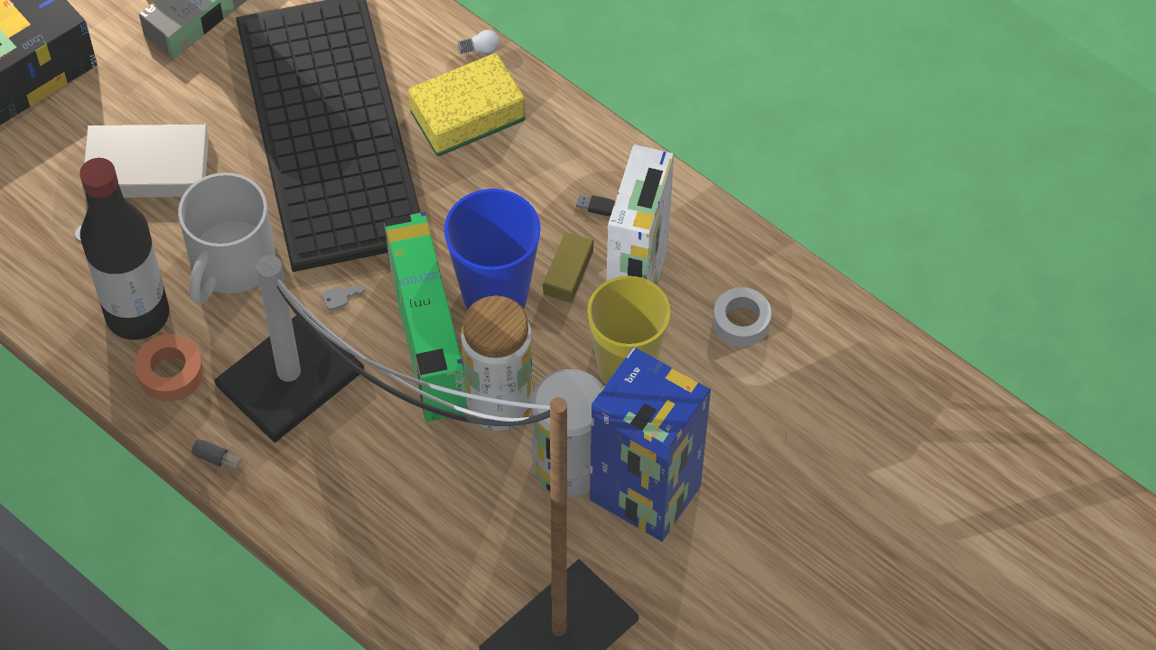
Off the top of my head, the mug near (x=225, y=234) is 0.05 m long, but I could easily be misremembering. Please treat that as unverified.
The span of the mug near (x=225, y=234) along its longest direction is 0.11 m.
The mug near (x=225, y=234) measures 0.08 m across.
